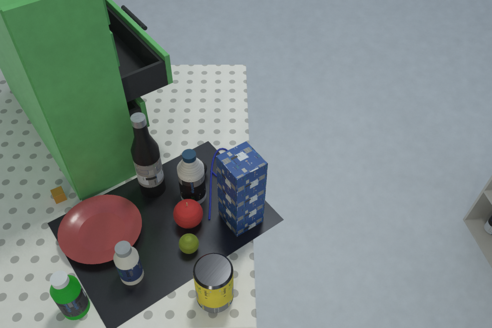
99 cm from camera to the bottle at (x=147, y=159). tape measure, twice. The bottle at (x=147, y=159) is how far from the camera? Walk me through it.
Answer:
Distance = 99.0 cm (your figure)
Answer: 99.0 cm
